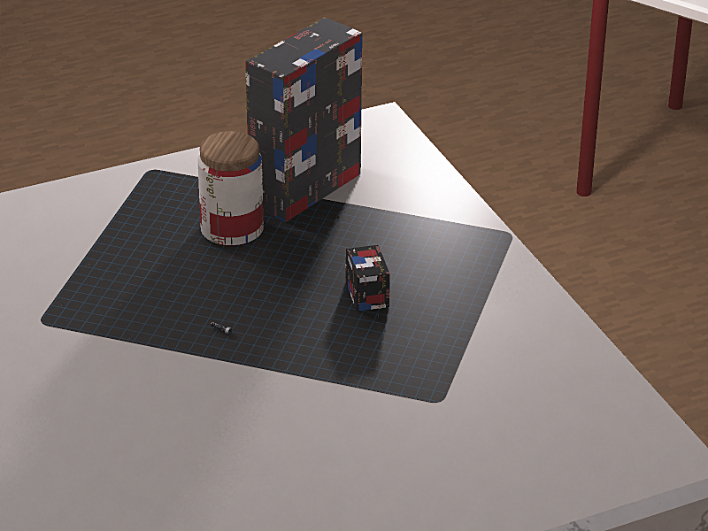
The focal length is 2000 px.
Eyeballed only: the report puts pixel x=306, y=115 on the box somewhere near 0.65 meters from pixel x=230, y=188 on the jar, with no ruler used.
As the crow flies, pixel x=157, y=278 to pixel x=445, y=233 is 0.37 meters.
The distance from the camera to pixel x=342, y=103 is 2.56 meters.
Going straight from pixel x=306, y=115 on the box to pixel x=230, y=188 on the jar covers 0.14 meters.
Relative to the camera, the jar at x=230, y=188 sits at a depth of 2.46 meters.
